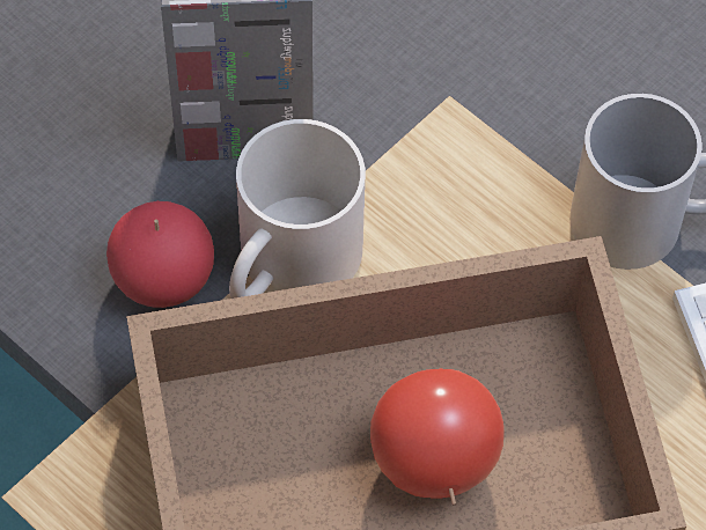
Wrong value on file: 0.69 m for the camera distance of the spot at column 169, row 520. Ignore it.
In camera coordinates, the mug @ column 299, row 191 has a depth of 1.47 m.
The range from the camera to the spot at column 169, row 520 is 1.28 m.
